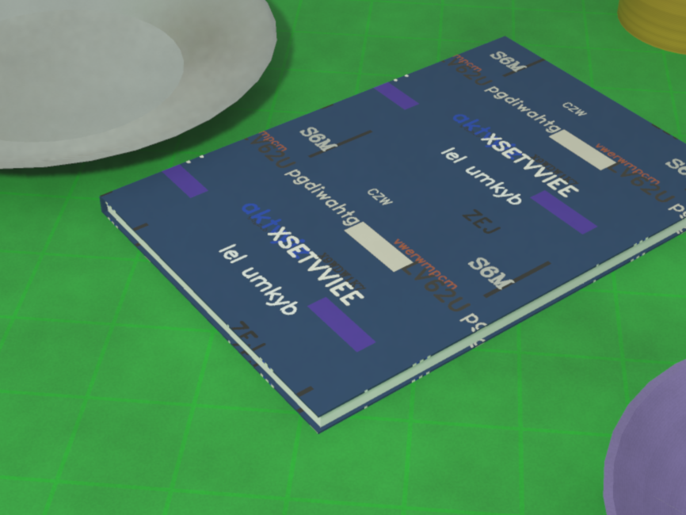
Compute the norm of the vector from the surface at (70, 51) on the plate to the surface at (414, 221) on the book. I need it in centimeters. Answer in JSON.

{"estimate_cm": 22.3}

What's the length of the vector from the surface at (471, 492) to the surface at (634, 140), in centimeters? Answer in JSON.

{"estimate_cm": 21.6}

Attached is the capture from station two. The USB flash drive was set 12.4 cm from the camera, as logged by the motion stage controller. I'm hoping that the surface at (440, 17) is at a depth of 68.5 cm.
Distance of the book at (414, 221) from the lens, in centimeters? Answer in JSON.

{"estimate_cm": 50.6}

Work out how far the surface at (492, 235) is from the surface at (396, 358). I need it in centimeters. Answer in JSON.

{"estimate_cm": 8.3}

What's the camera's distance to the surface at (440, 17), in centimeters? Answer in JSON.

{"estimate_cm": 66.1}

